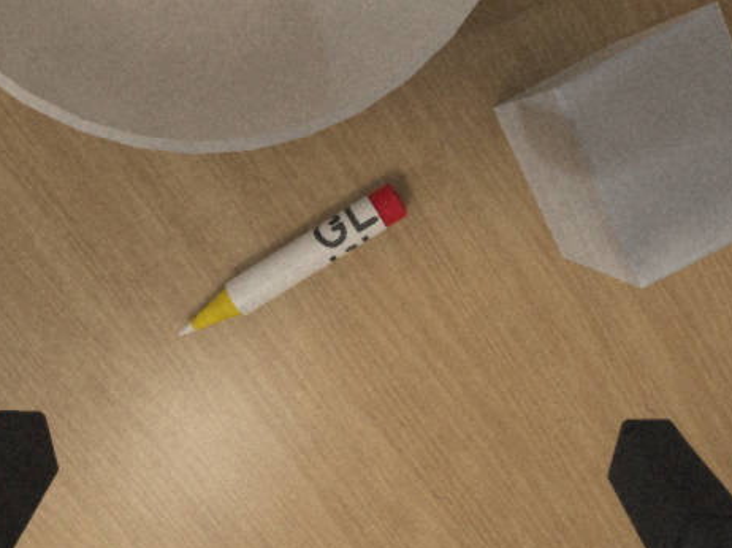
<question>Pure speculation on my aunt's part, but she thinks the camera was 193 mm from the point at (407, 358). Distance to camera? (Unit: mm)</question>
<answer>220 mm</answer>
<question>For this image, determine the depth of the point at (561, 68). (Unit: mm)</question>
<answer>205 mm</answer>
